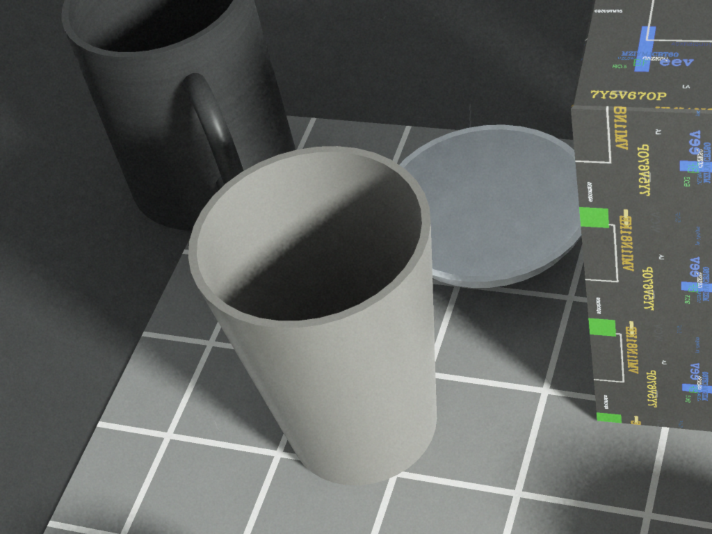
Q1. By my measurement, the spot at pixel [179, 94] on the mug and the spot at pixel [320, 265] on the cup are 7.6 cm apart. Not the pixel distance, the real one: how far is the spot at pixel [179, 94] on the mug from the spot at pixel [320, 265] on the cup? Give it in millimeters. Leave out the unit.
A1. 76

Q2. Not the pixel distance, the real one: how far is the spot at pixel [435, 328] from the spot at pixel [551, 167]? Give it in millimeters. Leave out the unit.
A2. 66

